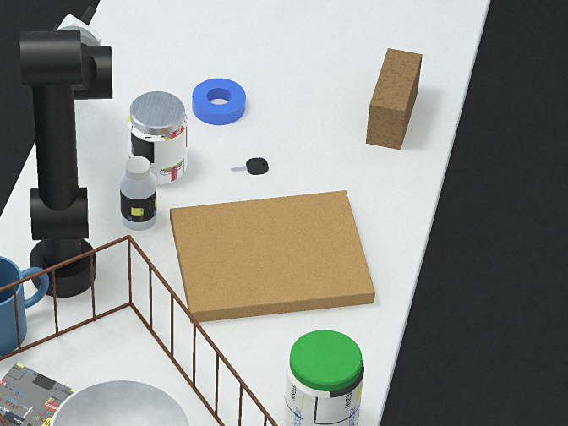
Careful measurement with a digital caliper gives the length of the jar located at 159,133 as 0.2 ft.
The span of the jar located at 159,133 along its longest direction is 0.2 ft.
